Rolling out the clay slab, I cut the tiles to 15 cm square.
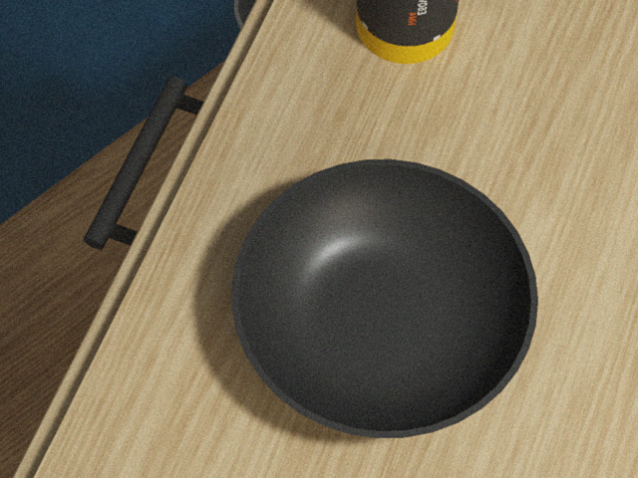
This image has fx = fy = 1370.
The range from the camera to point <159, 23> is 194.8 cm.
